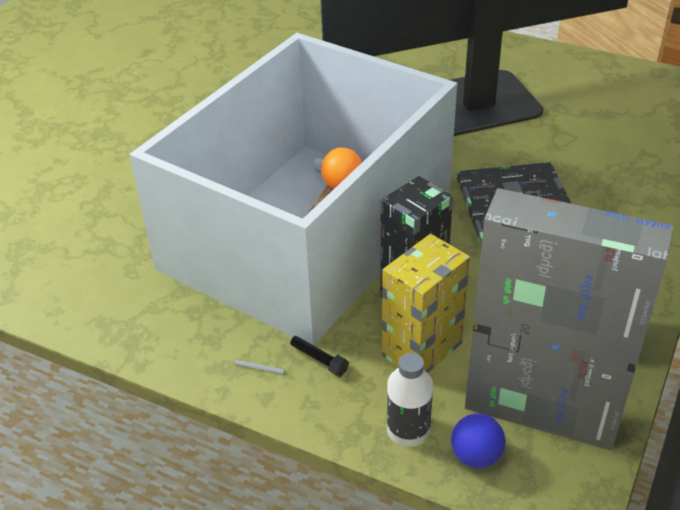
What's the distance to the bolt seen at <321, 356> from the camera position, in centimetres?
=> Roughly 126.3 cm.
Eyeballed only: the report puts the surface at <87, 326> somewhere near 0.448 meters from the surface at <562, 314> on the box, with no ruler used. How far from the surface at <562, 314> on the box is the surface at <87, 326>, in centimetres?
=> Roughly 68.9 cm.
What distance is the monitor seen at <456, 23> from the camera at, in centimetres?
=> Roughly 161.3 cm.
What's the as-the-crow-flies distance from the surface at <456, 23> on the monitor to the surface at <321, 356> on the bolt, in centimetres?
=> Roughly 68.7 cm.
